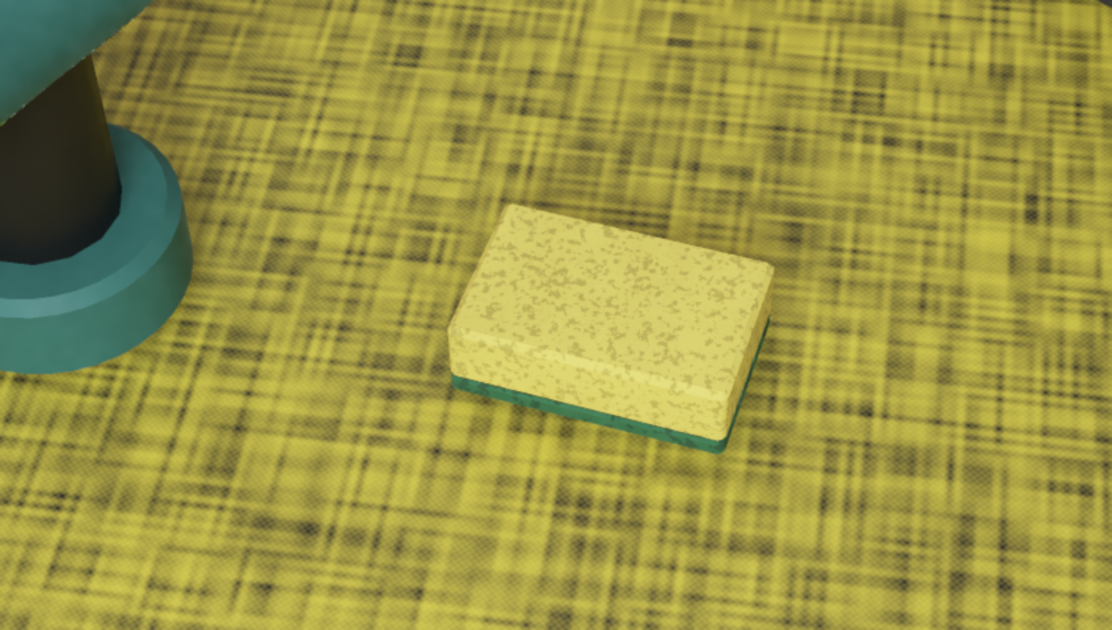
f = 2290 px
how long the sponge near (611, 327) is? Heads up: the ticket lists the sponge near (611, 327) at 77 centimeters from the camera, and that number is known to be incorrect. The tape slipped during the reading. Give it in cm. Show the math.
Distance ≈ 70.0 cm
Opposite edges: (465, 289), (755, 362)
Size in the image = √((755 - 465)² + (362 - 289)²) = 299 px
Actual size = distance · size in the image / focal length = 70.0 · 299 / 2290 = 9.1 cm
